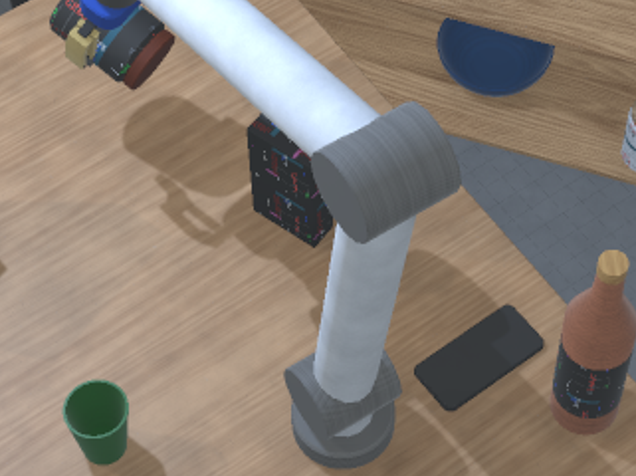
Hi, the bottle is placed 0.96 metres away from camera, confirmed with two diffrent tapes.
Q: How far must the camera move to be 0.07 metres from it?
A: 0.89 metres
